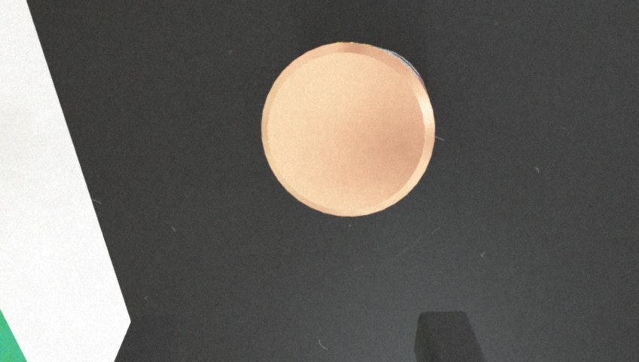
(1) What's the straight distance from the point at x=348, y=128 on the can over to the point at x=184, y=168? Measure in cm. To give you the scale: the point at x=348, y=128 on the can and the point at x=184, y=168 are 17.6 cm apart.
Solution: 17.6 cm
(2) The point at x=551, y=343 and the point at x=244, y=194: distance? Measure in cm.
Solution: 22.8 cm
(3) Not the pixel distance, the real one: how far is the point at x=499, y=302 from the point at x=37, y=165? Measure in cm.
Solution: 34.5 cm
